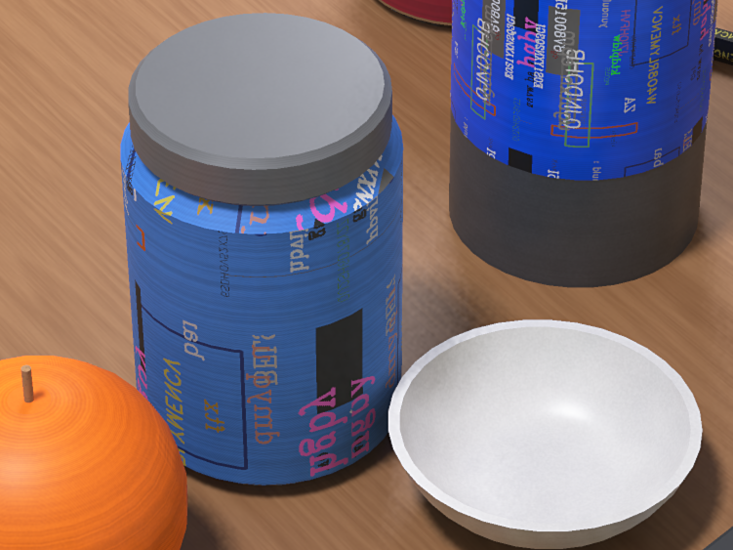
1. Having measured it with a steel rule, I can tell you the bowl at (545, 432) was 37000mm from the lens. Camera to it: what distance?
About 794mm, going by the photo. Is 37000mm a typo?
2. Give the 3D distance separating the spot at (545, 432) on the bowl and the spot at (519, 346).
approx. 25mm
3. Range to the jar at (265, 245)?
approx. 723mm
